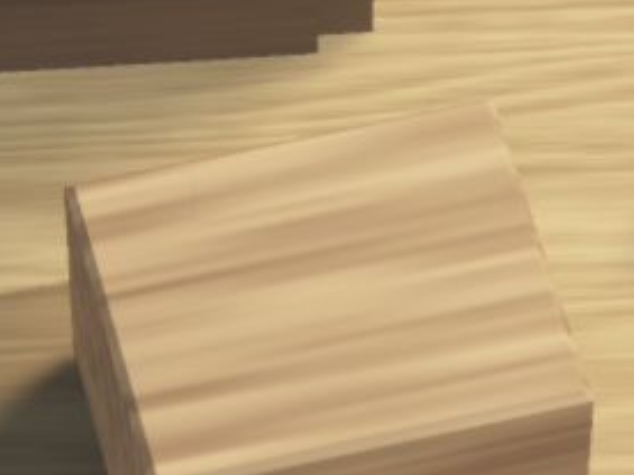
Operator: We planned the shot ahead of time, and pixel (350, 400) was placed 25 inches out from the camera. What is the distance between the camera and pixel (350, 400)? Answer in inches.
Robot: 25 inches
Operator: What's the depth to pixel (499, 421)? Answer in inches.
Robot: 25 inches
